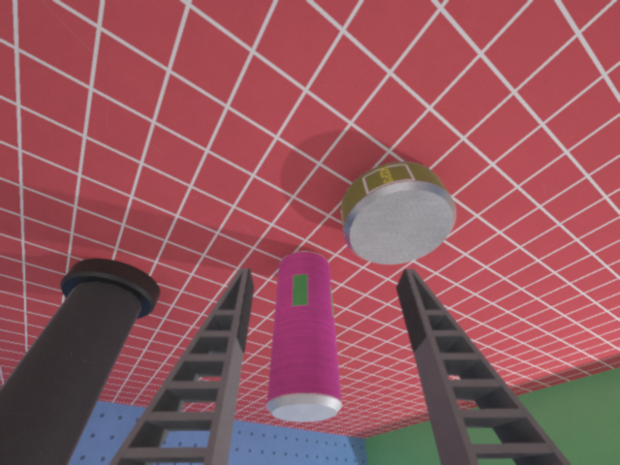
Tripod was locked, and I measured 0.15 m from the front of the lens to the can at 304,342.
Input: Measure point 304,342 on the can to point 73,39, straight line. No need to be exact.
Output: Between point 304,342 on the can and point 73,39, the distance is 0.17 m.
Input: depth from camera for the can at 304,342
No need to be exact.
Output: The scene depth at the can at 304,342 is 0.15 m.
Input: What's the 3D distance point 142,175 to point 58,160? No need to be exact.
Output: The vector from point 142,175 to point 58,160 has a length of 0.04 m.
